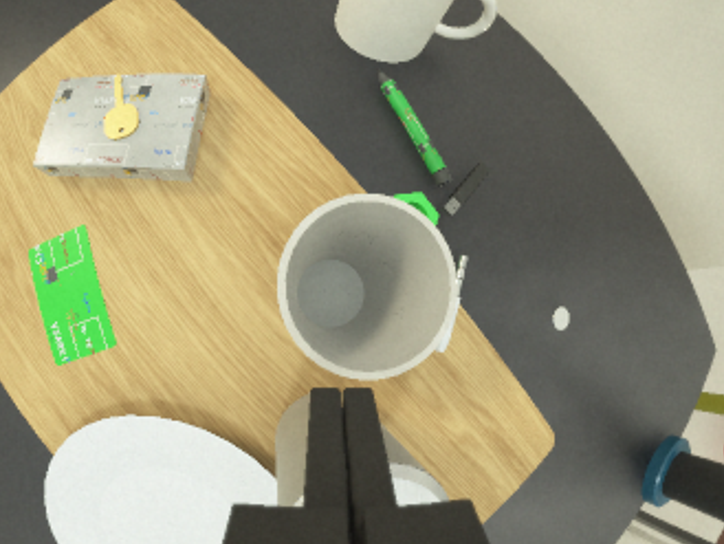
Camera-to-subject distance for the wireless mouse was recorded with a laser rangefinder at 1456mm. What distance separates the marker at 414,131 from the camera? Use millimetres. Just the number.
251
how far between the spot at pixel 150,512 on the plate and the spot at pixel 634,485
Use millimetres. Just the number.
484
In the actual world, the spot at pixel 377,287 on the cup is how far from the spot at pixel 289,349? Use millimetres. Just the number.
68
